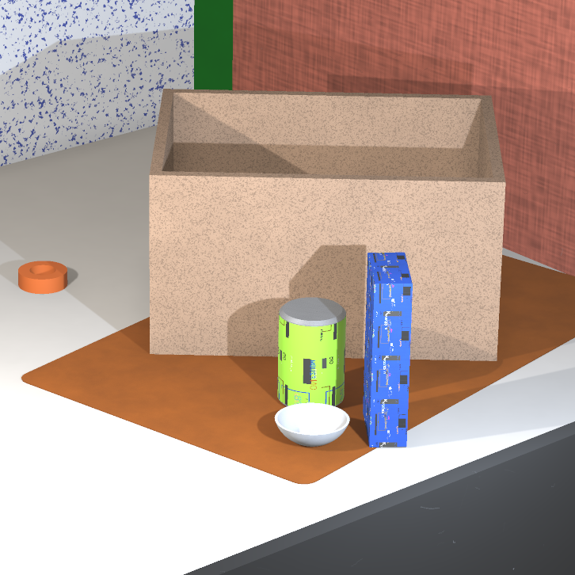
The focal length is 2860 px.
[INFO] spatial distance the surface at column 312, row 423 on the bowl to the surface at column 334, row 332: 0.1 meters.
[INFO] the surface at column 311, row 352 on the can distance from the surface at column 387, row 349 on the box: 0.12 meters.
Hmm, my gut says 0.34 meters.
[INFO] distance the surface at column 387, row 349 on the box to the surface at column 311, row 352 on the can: 0.12 meters.
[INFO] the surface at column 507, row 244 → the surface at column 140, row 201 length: 0.49 meters.
